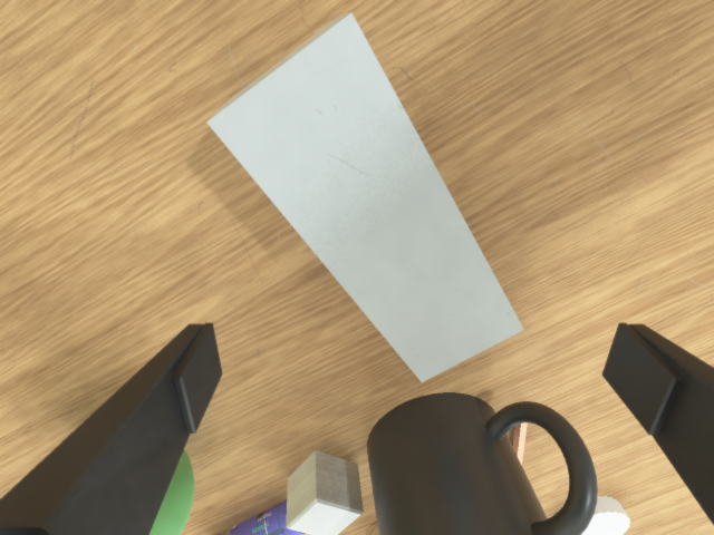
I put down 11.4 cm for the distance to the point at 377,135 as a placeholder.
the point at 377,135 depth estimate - 11.1 cm.
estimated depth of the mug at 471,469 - 18.3 cm.
